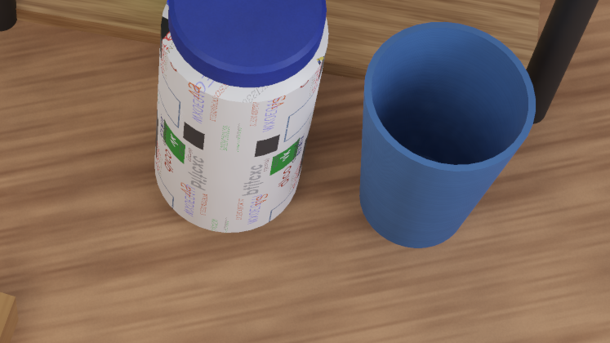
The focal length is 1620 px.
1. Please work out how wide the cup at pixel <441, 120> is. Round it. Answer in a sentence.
The true width of the cup at pixel <441, 120> is 7 centimeters.
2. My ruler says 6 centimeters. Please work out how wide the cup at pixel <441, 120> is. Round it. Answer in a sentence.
Measured across, the cup at pixel <441, 120> comes to 6 centimeters.
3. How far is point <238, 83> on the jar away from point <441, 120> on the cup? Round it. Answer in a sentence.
Between point <238, 83> on the jar and point <441, 120> on the cup, the distance is 14 centimeters.
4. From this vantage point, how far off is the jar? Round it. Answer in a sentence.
The distance from the camera to the jar is 58 centimeters.
